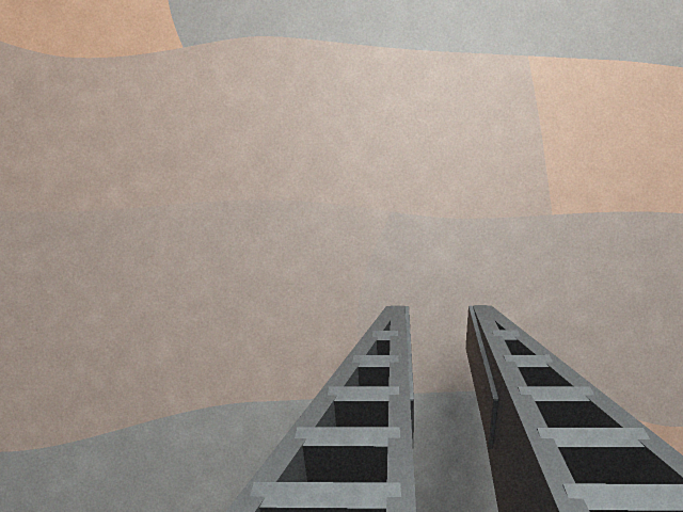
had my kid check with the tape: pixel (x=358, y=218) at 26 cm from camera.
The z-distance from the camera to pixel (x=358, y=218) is 26 cm.
